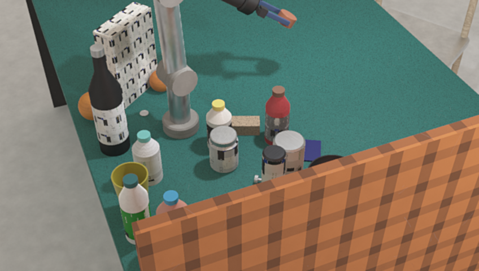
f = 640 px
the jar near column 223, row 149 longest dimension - 11 centimetres
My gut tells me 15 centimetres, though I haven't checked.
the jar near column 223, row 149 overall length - 11 centimetres
